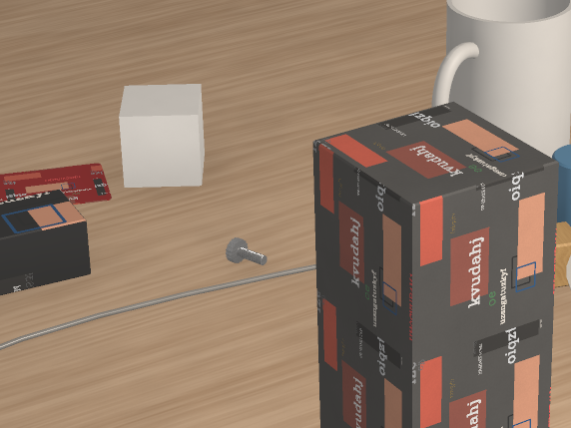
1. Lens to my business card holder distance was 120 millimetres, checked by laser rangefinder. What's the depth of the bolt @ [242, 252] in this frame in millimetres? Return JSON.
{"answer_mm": 1170}
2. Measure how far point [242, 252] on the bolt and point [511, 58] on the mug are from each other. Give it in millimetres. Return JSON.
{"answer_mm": 205}
